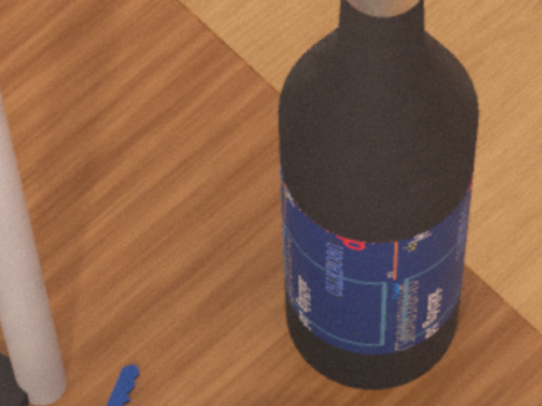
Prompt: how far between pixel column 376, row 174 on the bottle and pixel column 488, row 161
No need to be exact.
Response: 1.1 m.

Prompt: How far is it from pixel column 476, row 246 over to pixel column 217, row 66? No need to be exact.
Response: 0.84 m.

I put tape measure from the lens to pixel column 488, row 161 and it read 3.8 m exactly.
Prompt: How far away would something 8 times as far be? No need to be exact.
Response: 30.4 m.

